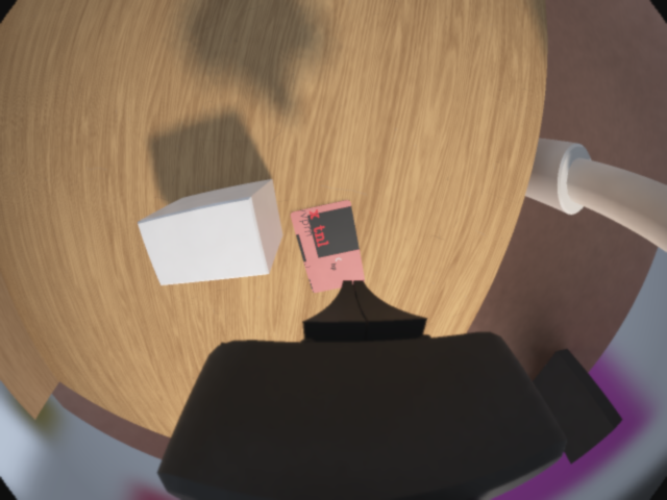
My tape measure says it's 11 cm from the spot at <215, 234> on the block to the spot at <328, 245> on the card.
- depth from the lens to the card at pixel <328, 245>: 22.9 cm.
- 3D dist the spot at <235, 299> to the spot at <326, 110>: 20.5 cm.
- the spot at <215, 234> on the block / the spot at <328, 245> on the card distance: 11 cm.
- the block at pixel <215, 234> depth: 14.4 cm.
